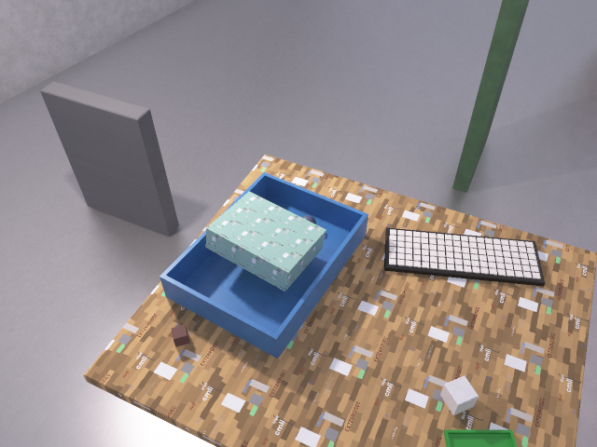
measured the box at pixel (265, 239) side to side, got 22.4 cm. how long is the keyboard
35.6 cm end to end.
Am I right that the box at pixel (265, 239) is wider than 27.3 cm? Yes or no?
no
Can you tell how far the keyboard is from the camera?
124.8 cm from the camera.
